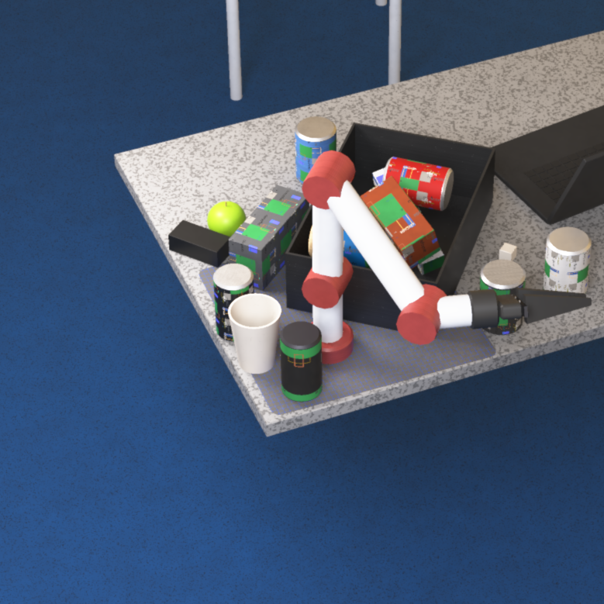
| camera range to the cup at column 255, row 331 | 3.4 metres. |
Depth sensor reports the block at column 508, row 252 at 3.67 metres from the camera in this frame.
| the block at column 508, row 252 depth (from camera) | 3.67 metres. |
